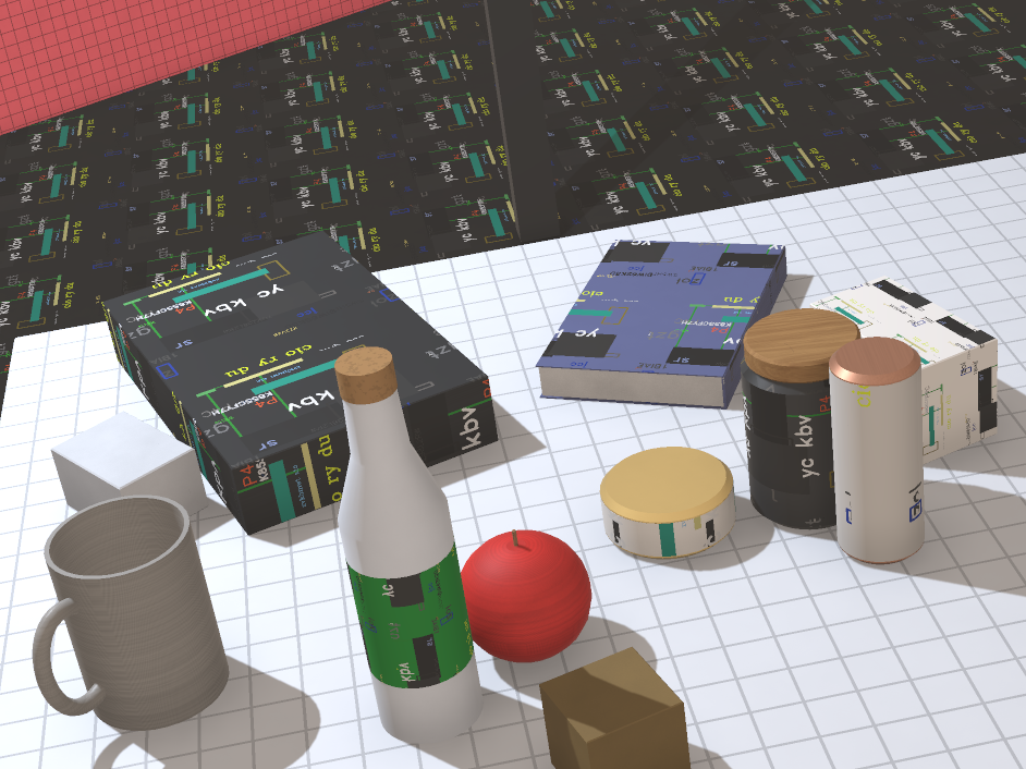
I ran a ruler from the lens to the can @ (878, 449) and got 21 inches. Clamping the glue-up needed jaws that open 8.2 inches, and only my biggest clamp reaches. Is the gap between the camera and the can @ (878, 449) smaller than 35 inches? Yes.
